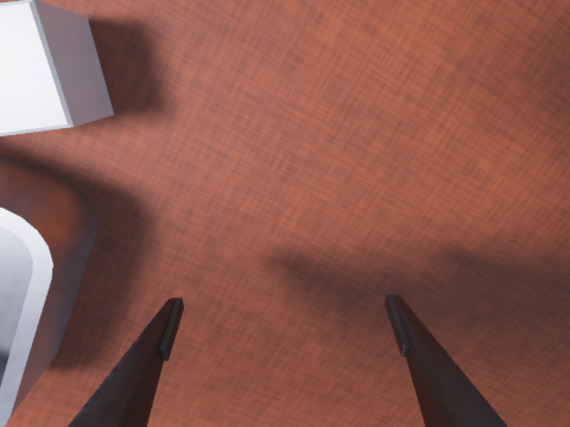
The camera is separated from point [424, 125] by 6 inches.
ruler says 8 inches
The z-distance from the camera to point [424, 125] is 8 inches.
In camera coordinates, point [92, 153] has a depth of 7.8 inches.
